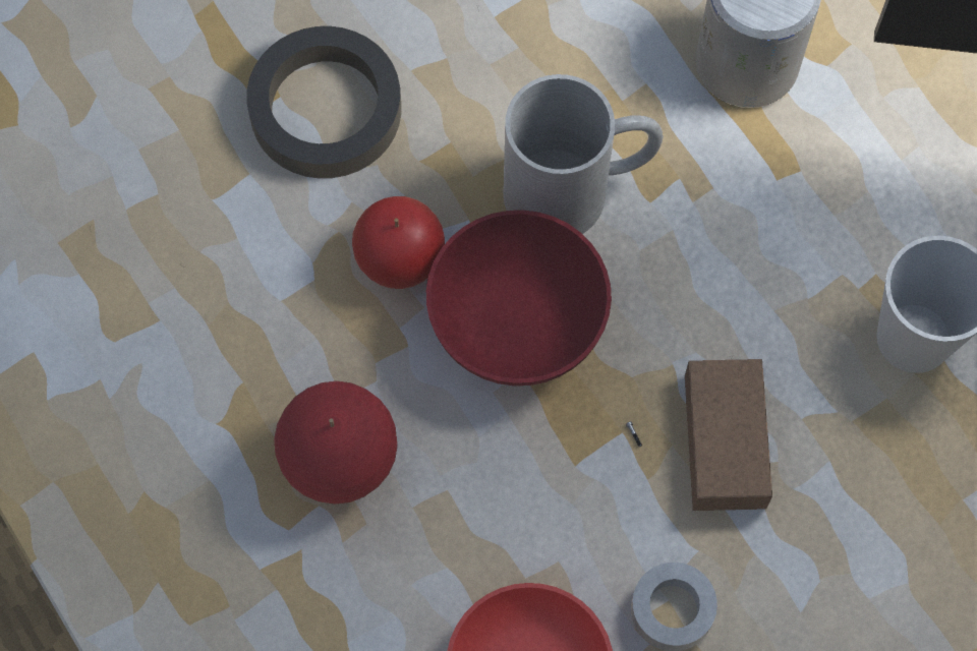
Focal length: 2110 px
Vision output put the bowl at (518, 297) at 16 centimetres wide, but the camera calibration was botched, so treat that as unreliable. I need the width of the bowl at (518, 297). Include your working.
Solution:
Depth ~ 139.7 cm
Edge pixels: (455, 360), (582, 234)
Span in the image = sqrt((582 - 455)**2 + (360 - 234)**2) = 179 px
True span = depth * span in the image / focal length = 139.7 * 179 / 2110 = 11.9 cm
